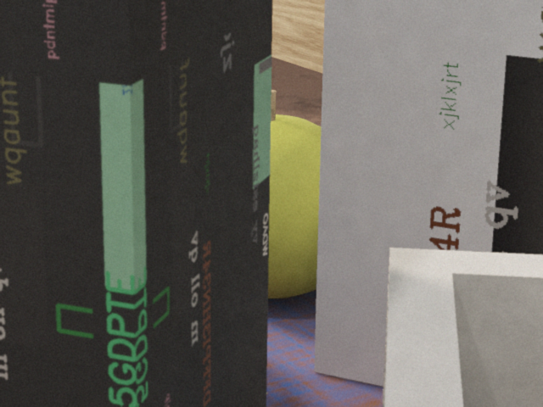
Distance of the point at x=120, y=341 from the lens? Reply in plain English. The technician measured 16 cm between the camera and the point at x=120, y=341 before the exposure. The depth of the point at x=120, y=341 is 16 cm.
